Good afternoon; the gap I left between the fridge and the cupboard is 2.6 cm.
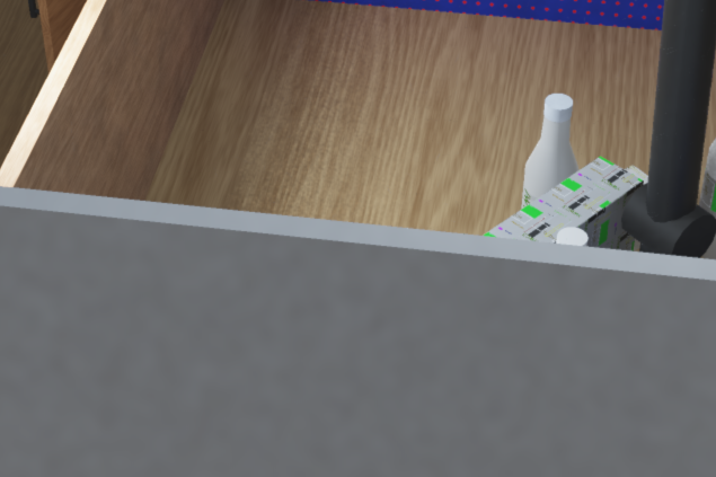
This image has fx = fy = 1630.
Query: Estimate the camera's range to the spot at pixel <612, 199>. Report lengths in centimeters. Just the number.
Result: 171.3
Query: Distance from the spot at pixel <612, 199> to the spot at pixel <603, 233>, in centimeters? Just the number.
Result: 4.1
